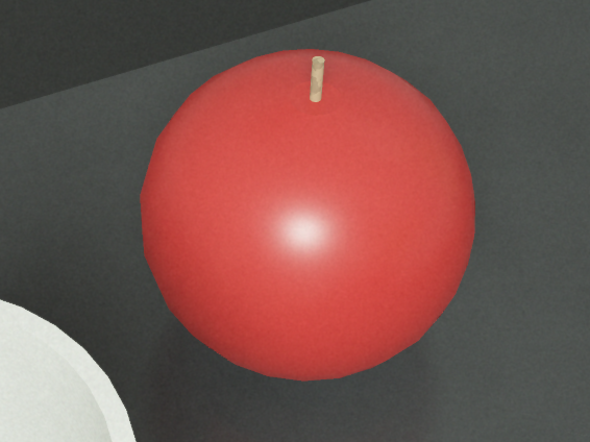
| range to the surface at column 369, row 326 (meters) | 0.266 |
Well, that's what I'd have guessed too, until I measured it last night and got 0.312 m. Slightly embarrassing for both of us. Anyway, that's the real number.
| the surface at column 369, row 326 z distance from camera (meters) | 0.312 |
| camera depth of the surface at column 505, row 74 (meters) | 0.451 |
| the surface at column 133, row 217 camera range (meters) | 0.395 |
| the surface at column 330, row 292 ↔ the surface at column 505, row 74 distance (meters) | 0.175 |
